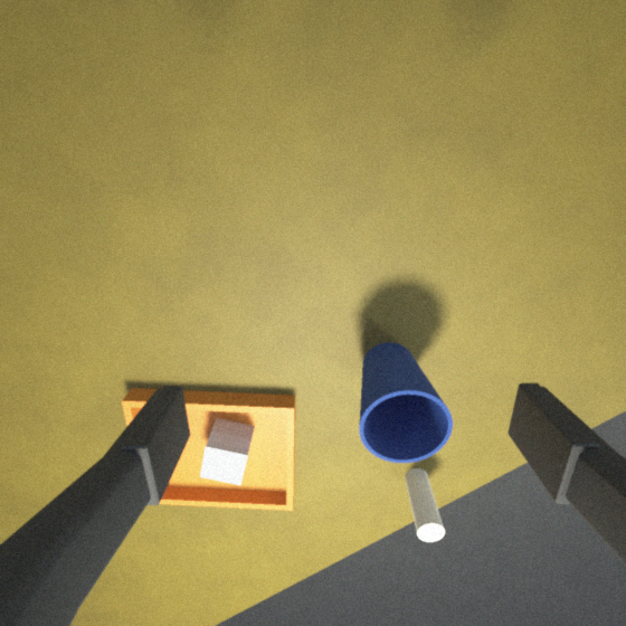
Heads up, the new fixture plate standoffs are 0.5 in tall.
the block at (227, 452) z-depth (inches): 13.3
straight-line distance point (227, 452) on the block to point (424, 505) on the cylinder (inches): 7.5
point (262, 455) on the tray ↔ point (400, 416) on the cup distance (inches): 6.2
